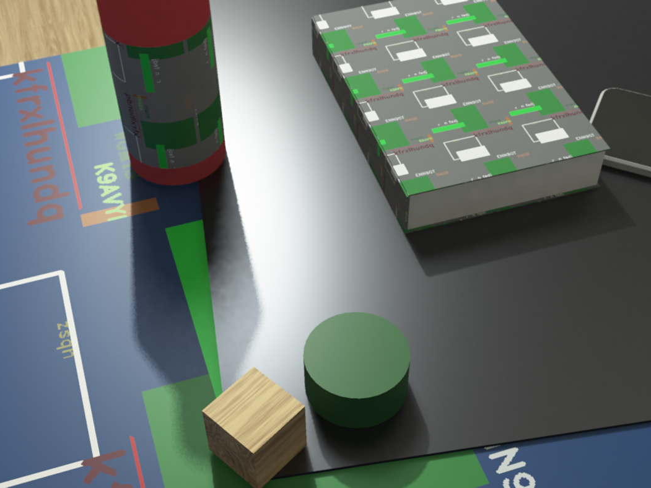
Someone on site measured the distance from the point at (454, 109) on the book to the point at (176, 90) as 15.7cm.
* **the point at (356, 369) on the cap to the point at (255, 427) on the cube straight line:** 5.6cm
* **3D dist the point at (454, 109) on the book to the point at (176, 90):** 15.7cm
